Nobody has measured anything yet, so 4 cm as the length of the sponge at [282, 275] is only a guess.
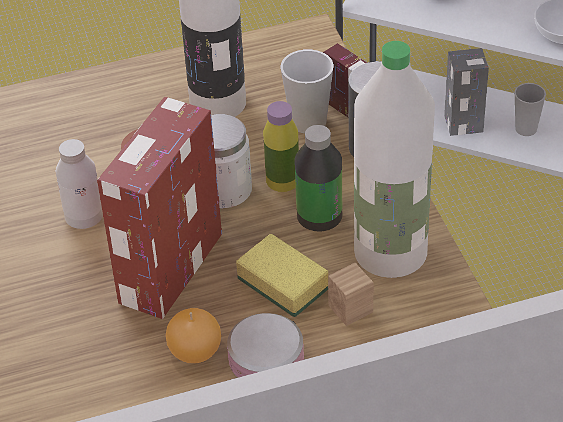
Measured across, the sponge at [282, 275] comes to 7 cm.
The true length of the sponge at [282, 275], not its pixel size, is 10 cm.
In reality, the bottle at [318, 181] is 5 cm wide.
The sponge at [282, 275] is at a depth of 172 cm.
